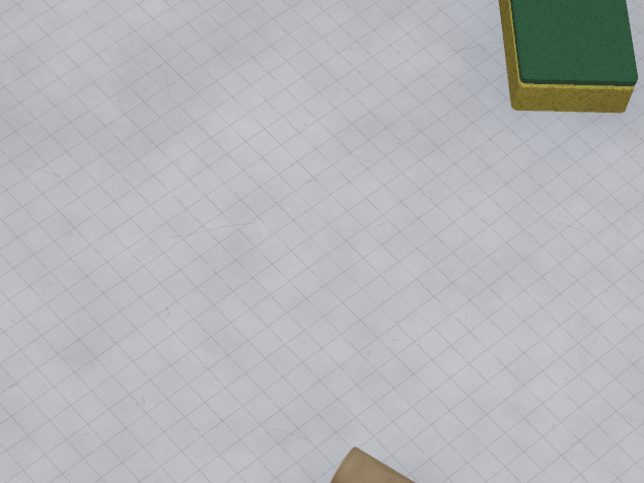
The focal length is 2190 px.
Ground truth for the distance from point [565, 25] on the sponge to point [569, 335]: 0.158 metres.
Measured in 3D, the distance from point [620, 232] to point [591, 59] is 0.085 metres.
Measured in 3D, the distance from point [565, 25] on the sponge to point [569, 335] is 0.158 metres.
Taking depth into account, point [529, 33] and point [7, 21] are 0.251 metres apart.
